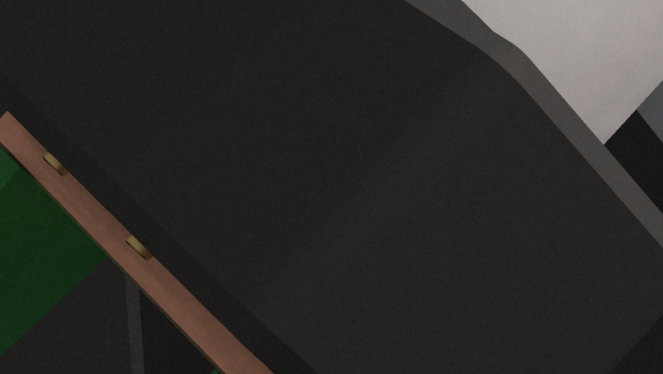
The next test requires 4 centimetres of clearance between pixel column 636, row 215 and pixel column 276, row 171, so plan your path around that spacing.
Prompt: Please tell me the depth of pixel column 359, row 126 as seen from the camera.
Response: 32 centimetres

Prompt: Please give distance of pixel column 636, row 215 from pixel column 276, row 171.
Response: 5 centimetres

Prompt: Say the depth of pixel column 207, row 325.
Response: 35 centimetres

